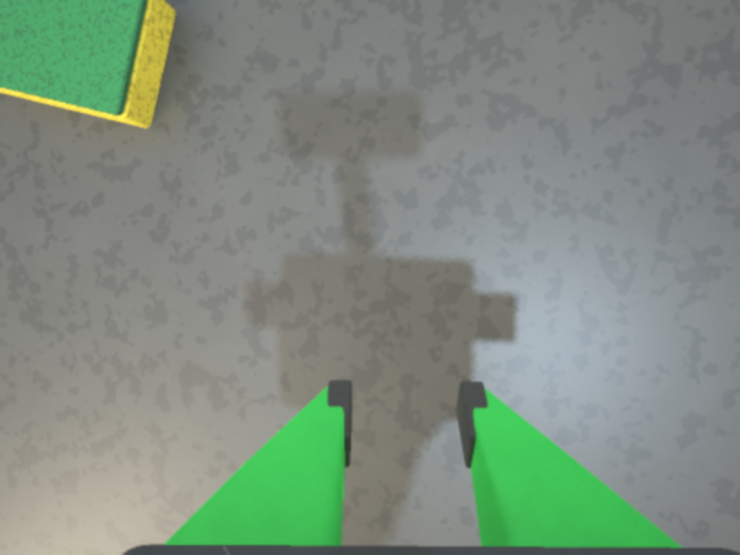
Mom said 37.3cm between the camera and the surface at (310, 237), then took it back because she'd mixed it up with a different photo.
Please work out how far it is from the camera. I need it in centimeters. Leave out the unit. 29.6
